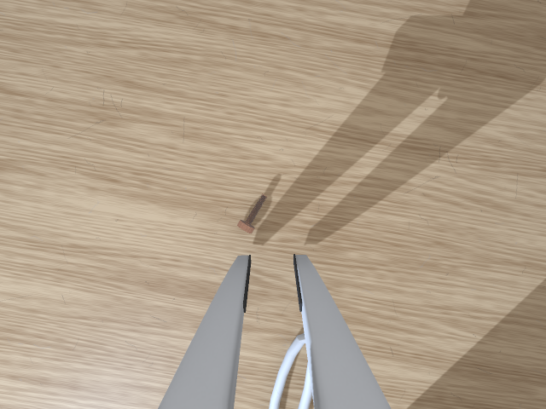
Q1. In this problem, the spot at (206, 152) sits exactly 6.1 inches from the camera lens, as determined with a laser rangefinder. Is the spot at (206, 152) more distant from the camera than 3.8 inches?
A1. Yes

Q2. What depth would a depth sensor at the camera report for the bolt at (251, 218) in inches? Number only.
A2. 5.9

